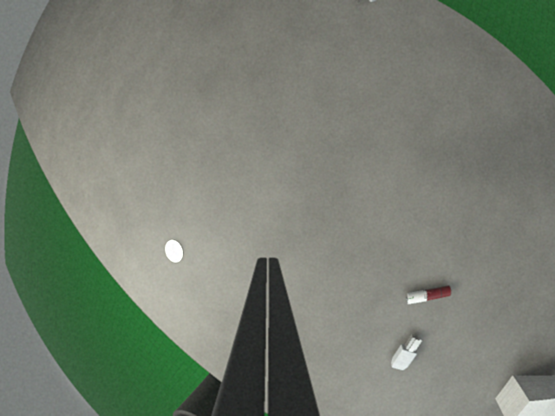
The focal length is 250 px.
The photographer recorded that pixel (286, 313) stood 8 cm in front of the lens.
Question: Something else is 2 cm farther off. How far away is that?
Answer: 10 cm

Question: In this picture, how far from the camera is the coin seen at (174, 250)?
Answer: 26.3 cm

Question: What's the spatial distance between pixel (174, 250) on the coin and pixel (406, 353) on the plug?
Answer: 26.7 cm

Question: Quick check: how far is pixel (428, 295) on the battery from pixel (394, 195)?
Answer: 9.5 cm

